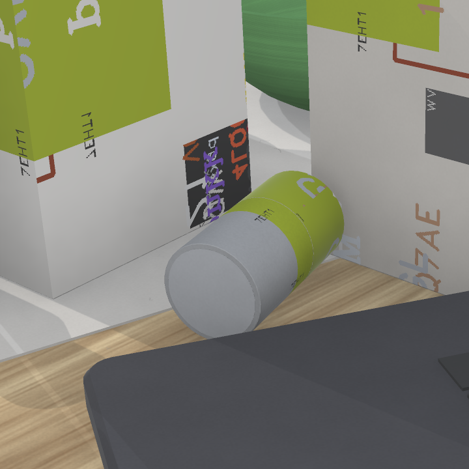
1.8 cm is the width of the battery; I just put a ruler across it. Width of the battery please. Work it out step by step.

Physical size: about 1.8 cm (given)
There's nothing to calculate: the width is 1.8 cm.
